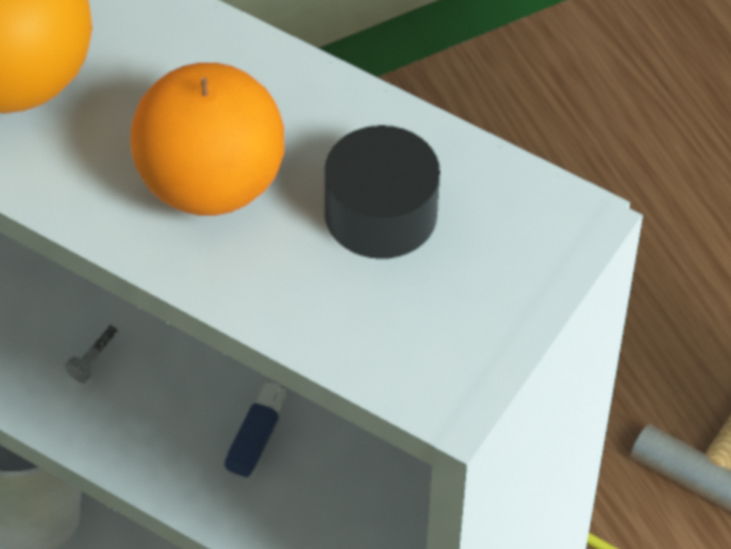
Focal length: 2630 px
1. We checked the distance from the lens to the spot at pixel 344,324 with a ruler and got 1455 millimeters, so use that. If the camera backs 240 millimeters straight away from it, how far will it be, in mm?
1695 millimeters
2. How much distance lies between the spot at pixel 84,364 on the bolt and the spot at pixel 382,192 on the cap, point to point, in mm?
353 millimeters
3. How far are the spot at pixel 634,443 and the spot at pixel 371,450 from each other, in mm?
695 millimeters
